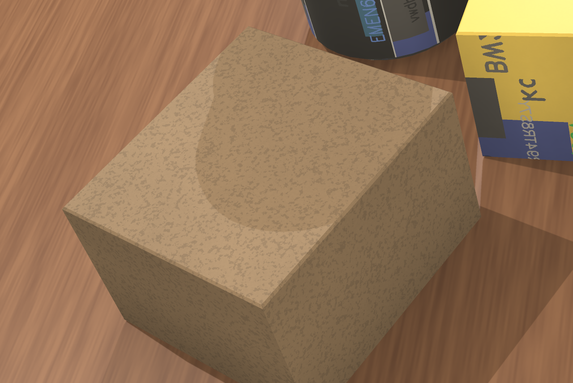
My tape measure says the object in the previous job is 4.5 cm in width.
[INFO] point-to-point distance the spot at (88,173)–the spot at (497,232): 17.9 cm
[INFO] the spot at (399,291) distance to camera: 44 cm
